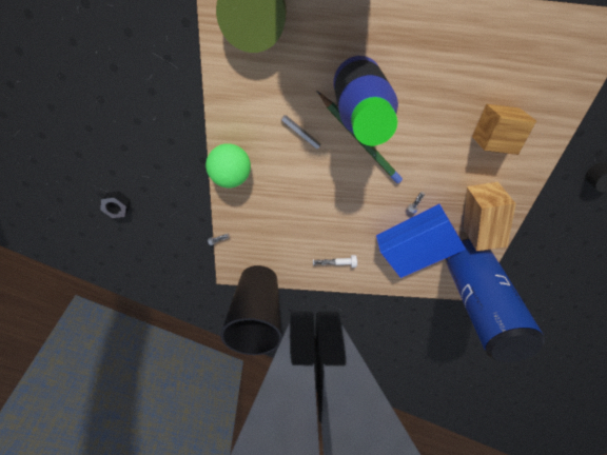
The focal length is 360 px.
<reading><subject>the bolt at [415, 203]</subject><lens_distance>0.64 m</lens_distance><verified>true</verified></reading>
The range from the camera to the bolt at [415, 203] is 0.64 m.
